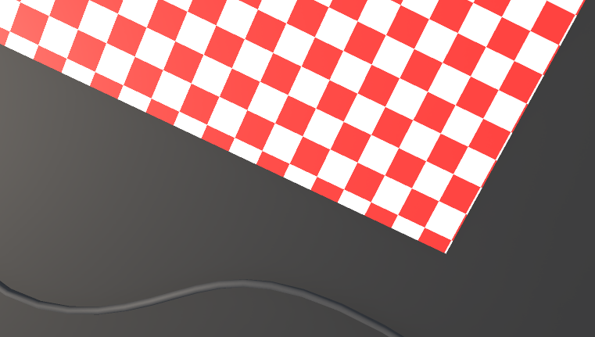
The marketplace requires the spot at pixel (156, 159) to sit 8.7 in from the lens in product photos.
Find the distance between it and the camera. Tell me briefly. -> Approximately 8.1 in.
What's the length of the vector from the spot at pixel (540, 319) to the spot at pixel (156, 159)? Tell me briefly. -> ~7.8 in
